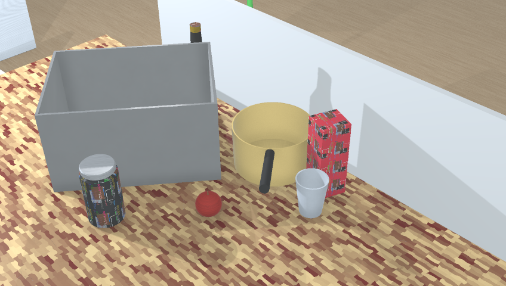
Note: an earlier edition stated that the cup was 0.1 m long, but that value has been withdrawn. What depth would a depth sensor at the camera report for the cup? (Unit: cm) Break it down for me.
Real span ≈ 11.1 cm
Edge pixels: (312, 168), (312, 217)
Span in the image = 217 - 168 = 49 px
Focal length ≈ 640 px
Distance from the camera = focal length * real span / span in the image = 640 * 11.1 / 49 = 145.0 cm
